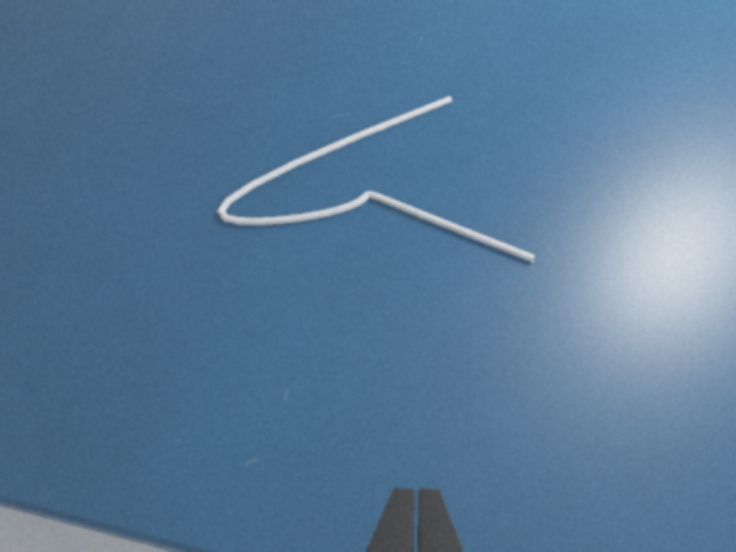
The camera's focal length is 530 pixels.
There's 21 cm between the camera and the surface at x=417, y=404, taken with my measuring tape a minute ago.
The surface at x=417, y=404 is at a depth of 21 cm.
